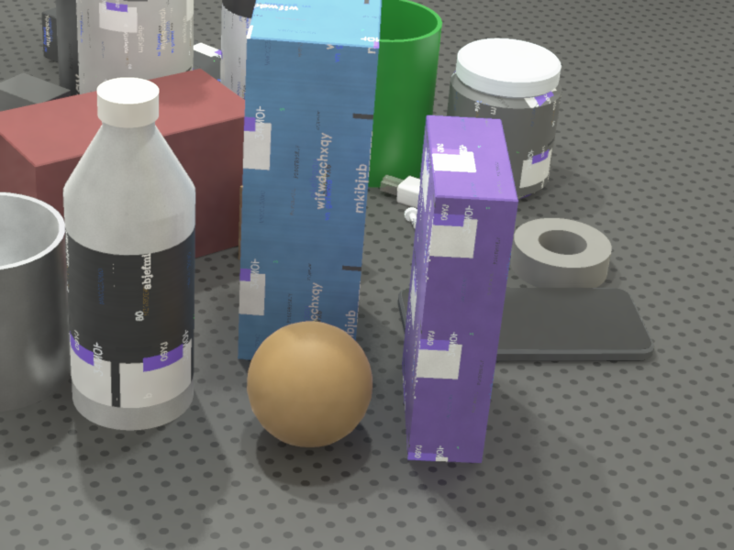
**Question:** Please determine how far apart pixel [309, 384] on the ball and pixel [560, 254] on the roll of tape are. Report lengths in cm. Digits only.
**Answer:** 25.9

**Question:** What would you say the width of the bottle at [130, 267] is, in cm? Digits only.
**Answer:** 6.5

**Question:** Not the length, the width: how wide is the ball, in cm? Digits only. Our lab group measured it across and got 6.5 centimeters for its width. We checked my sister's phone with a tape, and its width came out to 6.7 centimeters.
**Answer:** 6.5

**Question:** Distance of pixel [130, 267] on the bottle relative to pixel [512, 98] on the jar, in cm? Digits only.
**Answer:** 35.9

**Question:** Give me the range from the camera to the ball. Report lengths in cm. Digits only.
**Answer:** 75

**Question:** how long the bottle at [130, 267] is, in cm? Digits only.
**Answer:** 19

